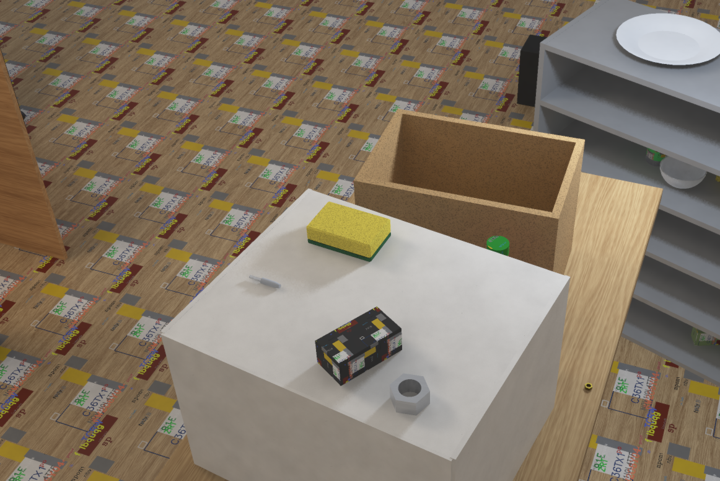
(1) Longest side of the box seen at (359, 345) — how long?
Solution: around 9.4 cm
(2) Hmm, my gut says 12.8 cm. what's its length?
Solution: around 9.4 cm
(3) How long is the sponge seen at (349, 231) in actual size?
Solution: around 9.8 cm
